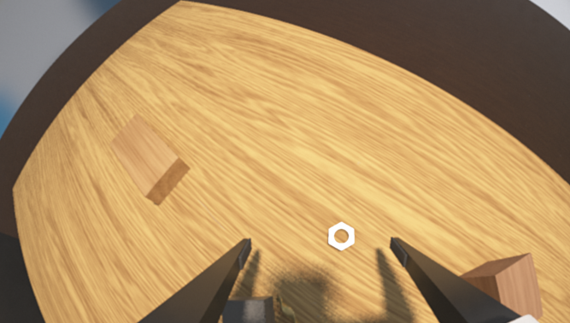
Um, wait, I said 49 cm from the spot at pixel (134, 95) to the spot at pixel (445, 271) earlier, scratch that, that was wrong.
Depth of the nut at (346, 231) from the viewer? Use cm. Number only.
18.6
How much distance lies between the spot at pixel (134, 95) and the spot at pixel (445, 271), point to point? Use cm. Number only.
40.7
